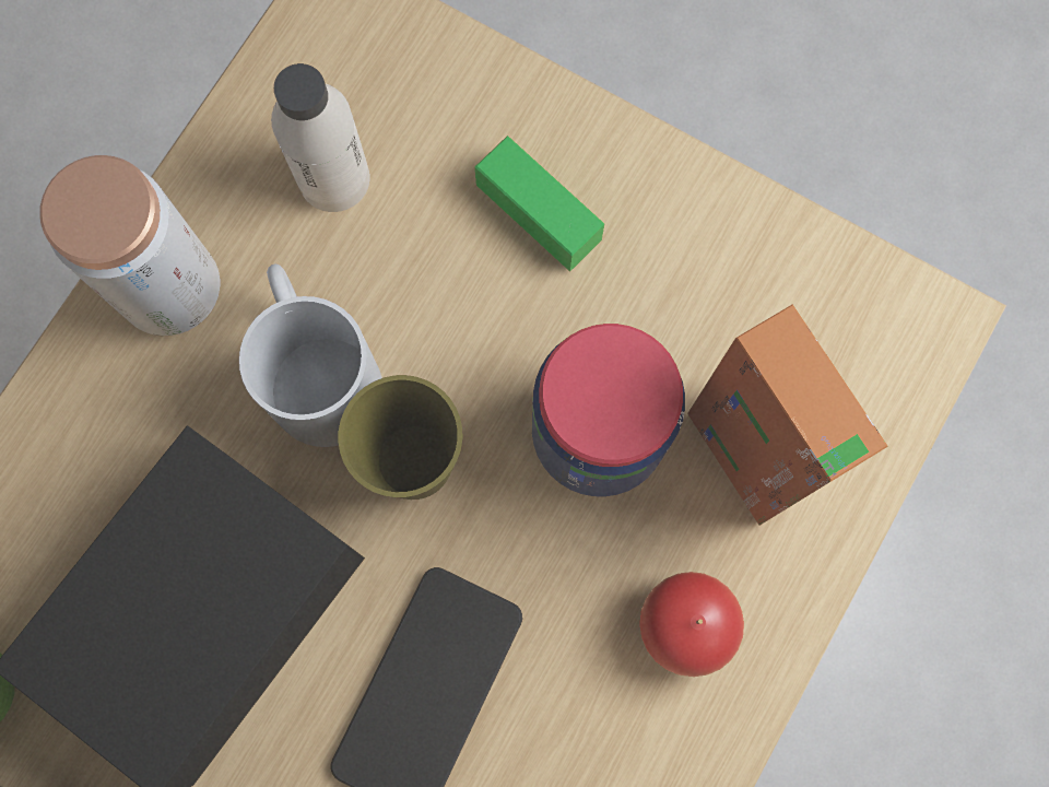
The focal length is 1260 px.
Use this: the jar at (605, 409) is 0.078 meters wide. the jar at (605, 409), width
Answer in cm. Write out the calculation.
Physical size ≈ 7.8 cm (your figure)
Answer: 7.8 cm
